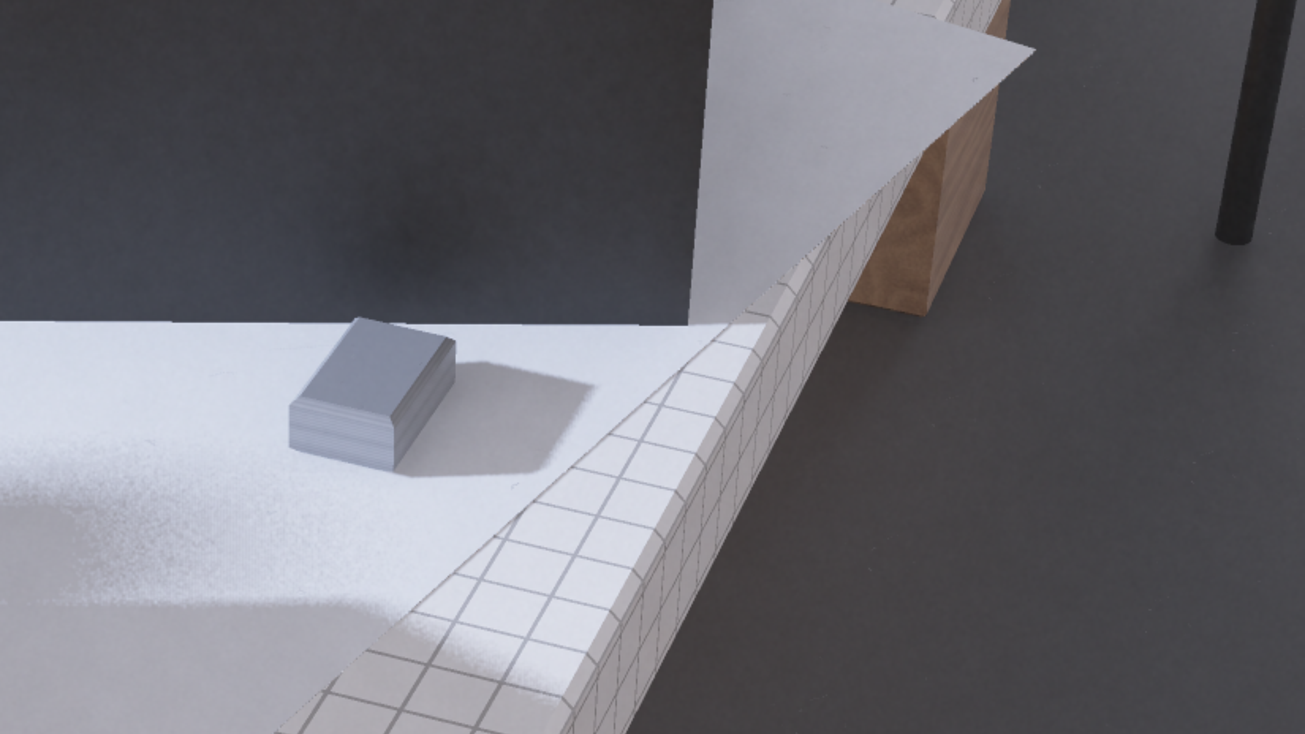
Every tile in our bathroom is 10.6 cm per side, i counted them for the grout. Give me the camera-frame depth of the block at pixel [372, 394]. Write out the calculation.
Actual size ~ 1.9 cm
Edges: (324, 360), (423, 428)
Size in the image = sqrt((423 - 324)**2 + (428 - 360)**2) = 120 px
Focal length ~ 3330 px
Distance from the camera = focal length * actual size / size in the image = 3330 * 1.9 / 120 = 52.7 cm
